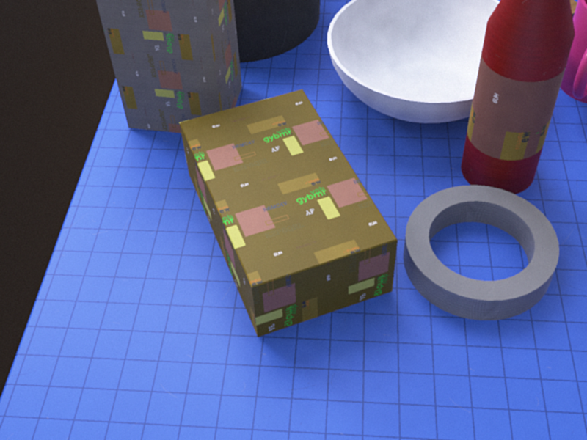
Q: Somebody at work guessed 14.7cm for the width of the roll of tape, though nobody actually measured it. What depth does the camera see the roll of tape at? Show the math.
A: Physical span: about 10.7 cm
Opposite edges: (406, 228), (552, 276)
Span in pixels = sqrt((552 - 406)^2 + (276 - 228)^2) = 154 px
Focal length: about 770 px
Depth = focal length * physical span / span in pixels = 770 * 10.7 / 154 = 53.5 cm
